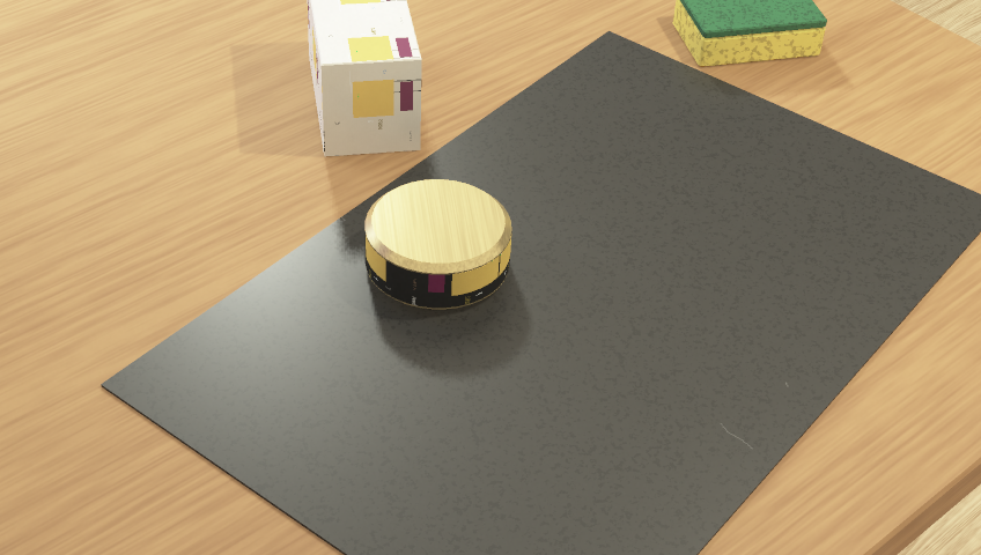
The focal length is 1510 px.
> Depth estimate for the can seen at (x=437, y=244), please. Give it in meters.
around 0.854m
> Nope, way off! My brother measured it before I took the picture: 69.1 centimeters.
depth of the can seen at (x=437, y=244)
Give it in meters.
0.691m
